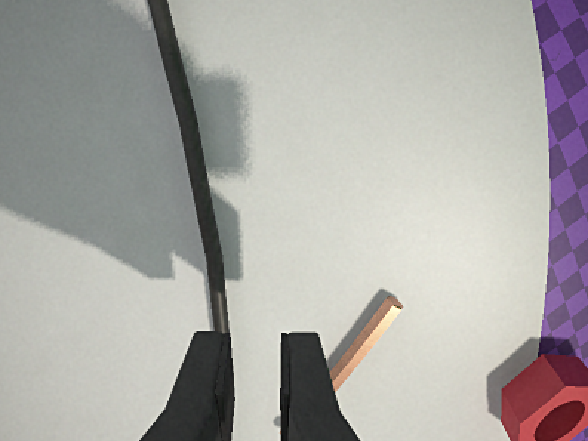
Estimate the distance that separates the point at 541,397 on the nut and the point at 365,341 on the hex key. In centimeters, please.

Estimated: 7.5 centimeters.

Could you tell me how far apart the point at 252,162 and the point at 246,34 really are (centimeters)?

Just about 3.4 centimeters.

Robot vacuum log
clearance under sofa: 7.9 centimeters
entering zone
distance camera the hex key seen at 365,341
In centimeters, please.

12.8 centimeters, roughly.

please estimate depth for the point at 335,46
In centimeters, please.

The camera is 10.3 centimeters from the point at 335,46.

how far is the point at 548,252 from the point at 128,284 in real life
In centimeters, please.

About 14.2 centimeters, straight-line.

